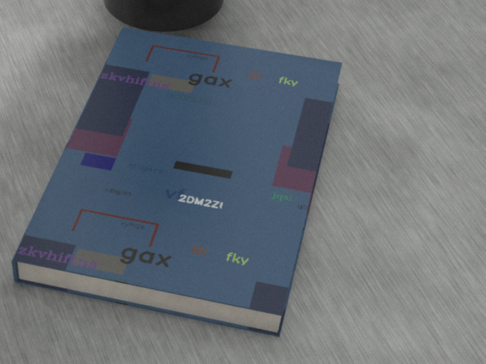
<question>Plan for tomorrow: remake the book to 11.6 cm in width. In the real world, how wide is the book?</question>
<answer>15 cm</answer>
